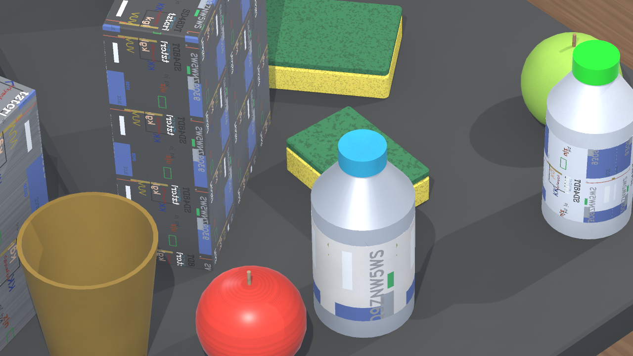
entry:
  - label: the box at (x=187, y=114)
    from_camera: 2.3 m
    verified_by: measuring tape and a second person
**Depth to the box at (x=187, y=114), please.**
2.3 m

